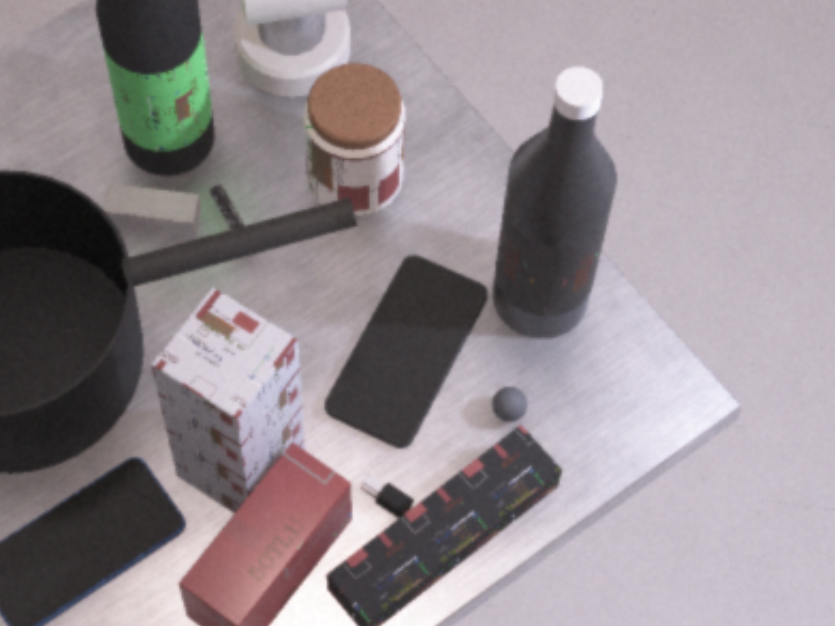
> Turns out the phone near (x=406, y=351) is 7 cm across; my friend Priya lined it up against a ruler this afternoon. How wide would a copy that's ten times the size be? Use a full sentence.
Going by the figure you gave, it's 70 cm.
